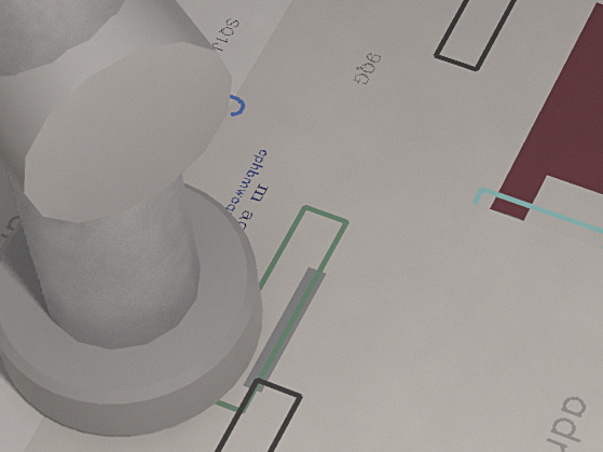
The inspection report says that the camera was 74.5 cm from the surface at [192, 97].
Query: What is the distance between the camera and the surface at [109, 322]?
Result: 83.6 cm
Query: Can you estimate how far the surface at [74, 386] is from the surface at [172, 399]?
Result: 3.2 cm
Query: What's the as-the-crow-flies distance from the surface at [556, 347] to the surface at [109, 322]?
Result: 15.1 cm
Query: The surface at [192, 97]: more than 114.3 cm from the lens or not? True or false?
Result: false
